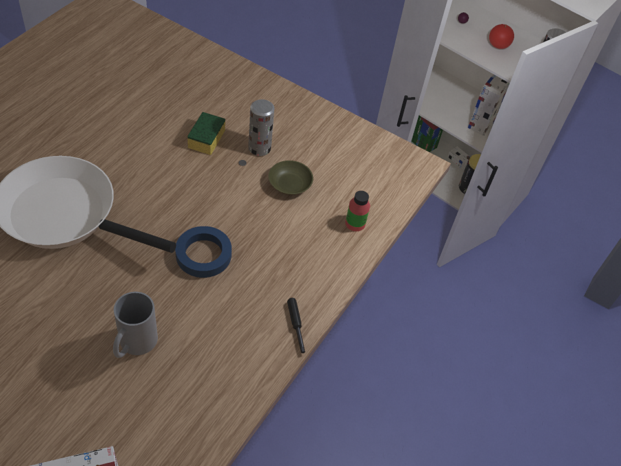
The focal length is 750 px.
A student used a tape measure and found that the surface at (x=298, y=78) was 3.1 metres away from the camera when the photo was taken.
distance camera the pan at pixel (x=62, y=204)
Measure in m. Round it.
The depth is 1.6 metres.
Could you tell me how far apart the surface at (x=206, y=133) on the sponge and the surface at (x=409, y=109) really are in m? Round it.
0.9 metres
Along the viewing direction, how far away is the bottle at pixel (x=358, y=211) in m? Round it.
The camera is 1.6 metres from the bottle at pixel (x=358, y=211).
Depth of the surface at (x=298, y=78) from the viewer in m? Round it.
The depth is 3.1 metres.
